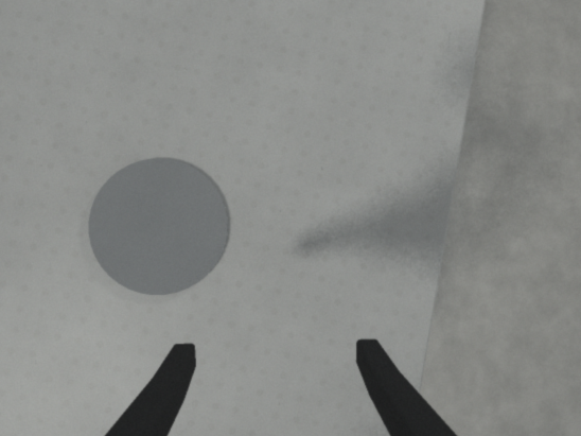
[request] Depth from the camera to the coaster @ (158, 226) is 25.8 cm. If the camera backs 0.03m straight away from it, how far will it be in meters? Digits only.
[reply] 0.288
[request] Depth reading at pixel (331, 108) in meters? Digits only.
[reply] 0.276
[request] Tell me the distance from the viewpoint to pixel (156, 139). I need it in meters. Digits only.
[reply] 0.265
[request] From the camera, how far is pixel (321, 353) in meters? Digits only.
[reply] 0.265
